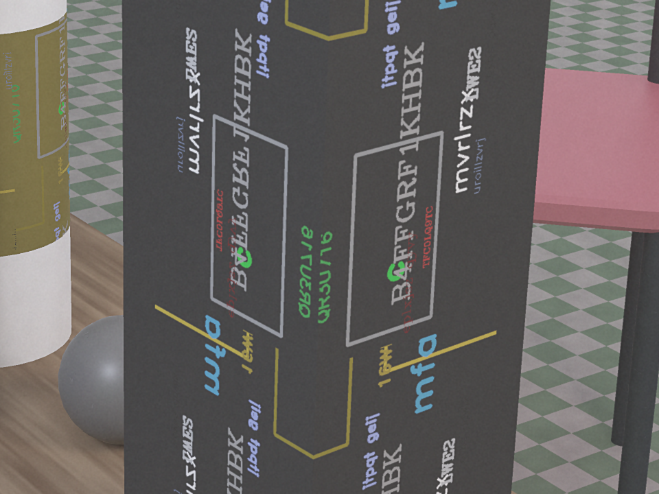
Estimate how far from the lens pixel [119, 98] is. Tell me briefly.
Around 3577mm.
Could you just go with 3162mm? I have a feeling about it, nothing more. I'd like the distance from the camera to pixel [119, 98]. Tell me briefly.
It's 3577mm away.
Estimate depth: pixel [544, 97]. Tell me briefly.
I'd say 2191mm.
